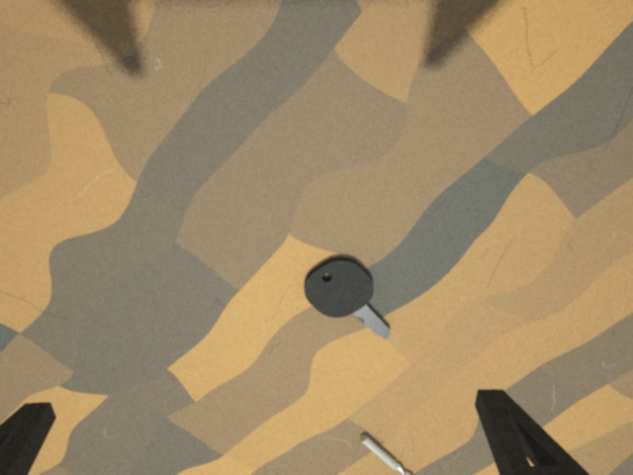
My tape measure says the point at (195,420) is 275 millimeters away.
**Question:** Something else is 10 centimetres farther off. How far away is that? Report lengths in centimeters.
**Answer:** That comes to 37.5 centimetres.

